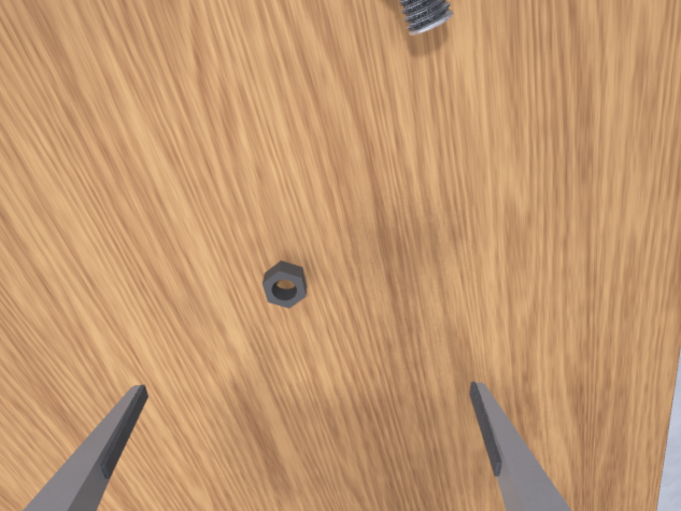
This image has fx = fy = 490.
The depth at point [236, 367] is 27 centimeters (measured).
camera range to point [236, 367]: 27 centimeters.
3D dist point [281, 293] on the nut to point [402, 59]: 12 centimeters.
